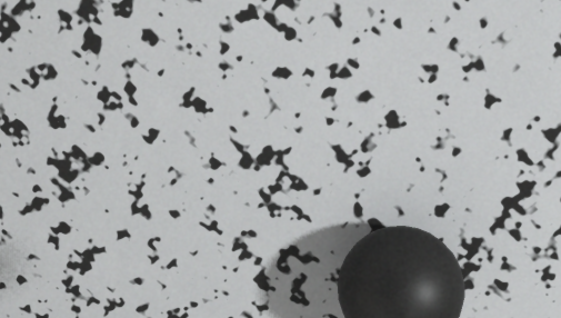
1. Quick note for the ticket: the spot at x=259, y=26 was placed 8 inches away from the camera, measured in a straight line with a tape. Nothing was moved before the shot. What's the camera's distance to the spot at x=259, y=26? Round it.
8 inches
